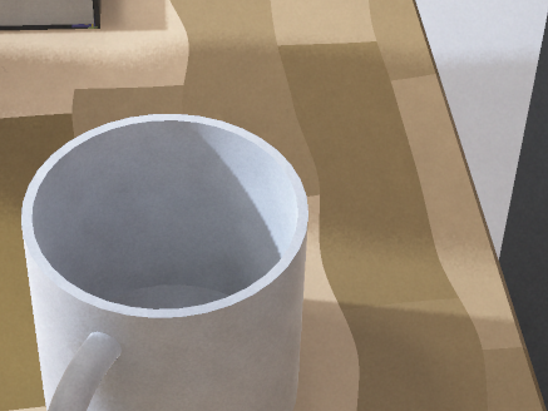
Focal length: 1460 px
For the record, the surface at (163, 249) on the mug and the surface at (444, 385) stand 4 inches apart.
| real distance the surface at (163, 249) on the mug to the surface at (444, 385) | 4 inches |
